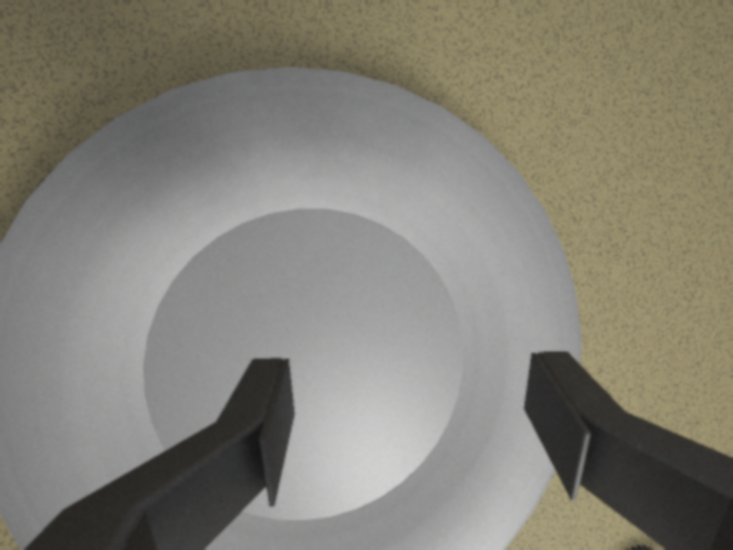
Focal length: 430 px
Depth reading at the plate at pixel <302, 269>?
7.8 inches
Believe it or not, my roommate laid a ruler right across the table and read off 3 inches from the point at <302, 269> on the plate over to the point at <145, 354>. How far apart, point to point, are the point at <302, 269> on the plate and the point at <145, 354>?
3 inches
